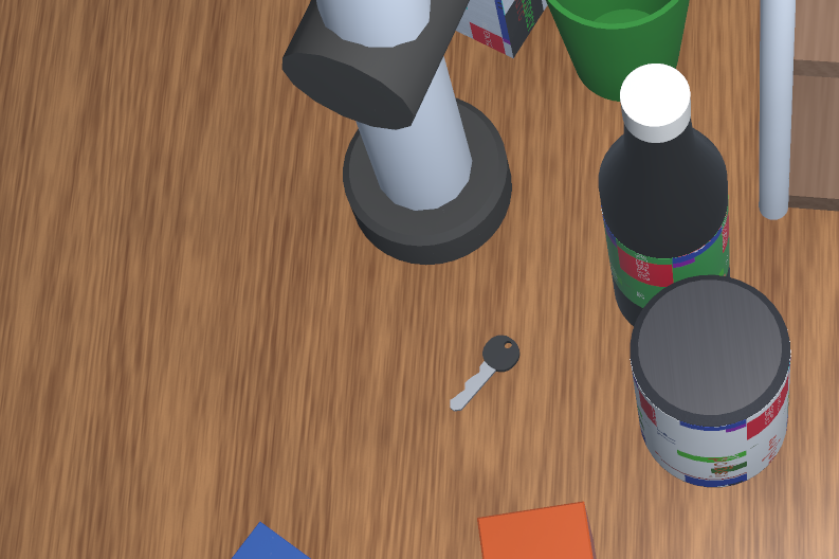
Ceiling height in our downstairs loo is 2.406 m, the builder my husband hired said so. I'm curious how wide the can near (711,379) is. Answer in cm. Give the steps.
Depth ~ 106.6 cm
Opposite edges: (634, 381), (788, 381)
Apparent size = 788 - 634 = 154 px
Focal length ~ 2320 px
True size = depth * apparent size / focal length = 106.6 * 154 / 2320 = 7.1 cm
